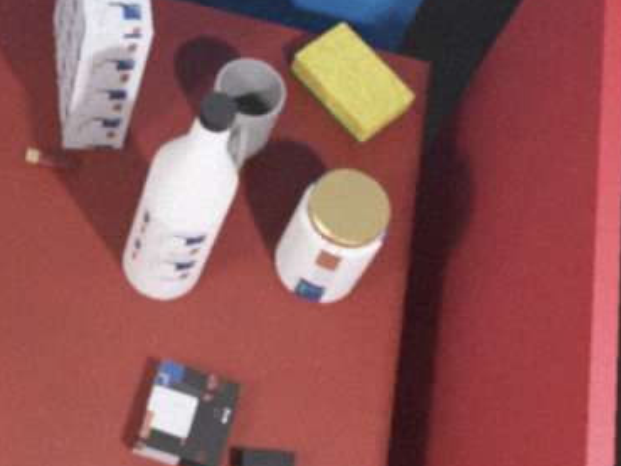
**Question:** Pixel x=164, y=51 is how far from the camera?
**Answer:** ~157 centimetres

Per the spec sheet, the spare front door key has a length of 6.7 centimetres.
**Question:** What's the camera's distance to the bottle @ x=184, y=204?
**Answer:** ~128 centimetres

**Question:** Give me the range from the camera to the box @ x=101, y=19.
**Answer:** ~132 centimetres

